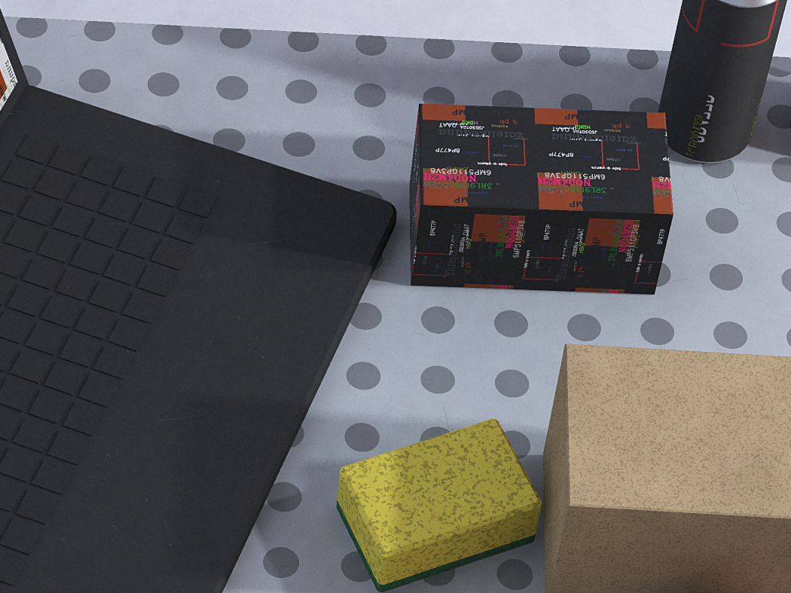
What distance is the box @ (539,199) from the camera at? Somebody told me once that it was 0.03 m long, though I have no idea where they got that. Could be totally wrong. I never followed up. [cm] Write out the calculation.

True span ~ 13.7 cm
Edge pixels: (409, 194), (672, 204)
Apparent span = sqrt((672 - 409)**2 + (204 - 194)**2) = 263 px
Focal length ~ 2840 px
Depth = focal length * true span / apparent span = 2840 * 13.7 / 263 = 147.9 cm
